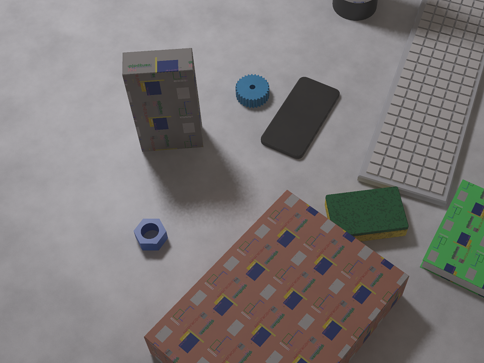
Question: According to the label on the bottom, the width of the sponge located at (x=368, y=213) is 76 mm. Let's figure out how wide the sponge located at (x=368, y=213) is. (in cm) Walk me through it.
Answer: True size = 7.6 cm (given)
There's nothing to calculate: the width is 7.6 cm.
